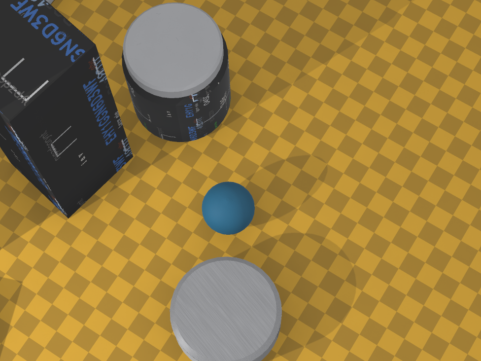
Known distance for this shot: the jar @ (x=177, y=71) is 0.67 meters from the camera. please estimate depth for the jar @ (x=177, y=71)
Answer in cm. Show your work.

Distance ≈ 67.0 cm, as given
Answer: 67.0 cm
